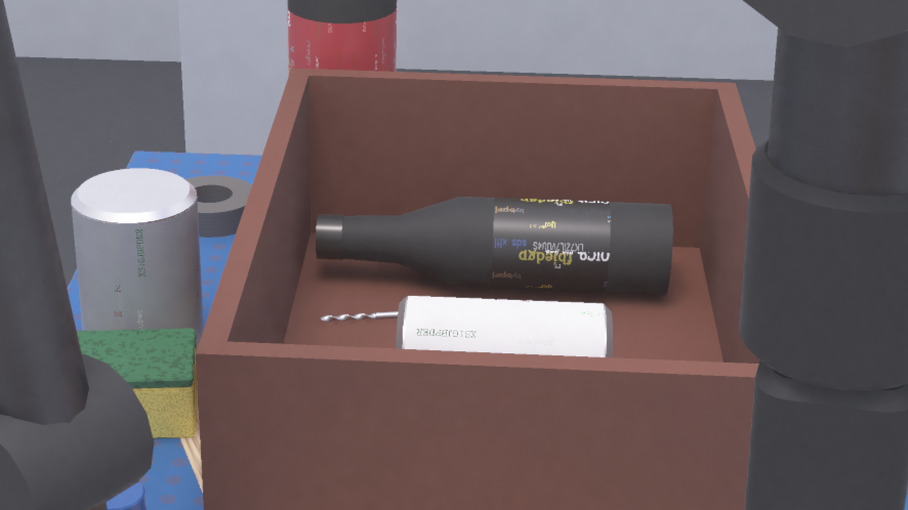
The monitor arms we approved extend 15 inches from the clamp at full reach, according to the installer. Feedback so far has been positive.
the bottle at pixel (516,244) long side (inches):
9
